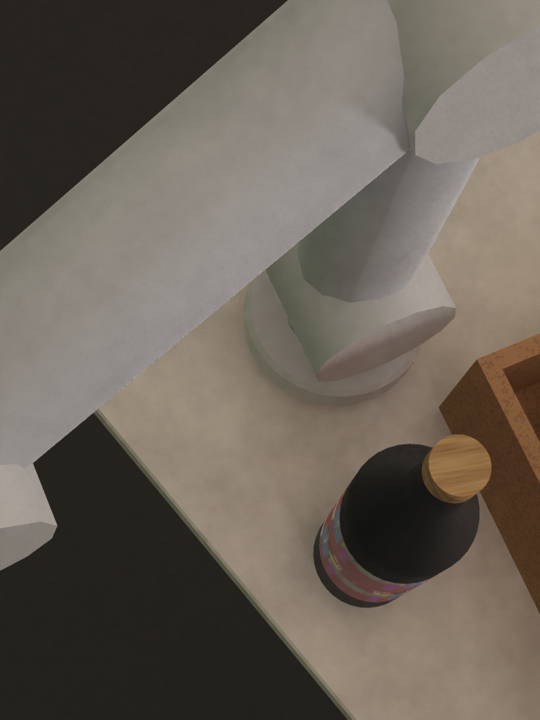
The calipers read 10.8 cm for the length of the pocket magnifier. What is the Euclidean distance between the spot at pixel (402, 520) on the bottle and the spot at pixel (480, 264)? about 35.3 cm
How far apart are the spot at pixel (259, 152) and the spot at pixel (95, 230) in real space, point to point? about 7.4 cm
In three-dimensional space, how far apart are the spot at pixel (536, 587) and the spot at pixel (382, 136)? about 44.8 cm
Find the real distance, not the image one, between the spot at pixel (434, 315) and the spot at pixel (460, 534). about 18.1 cm
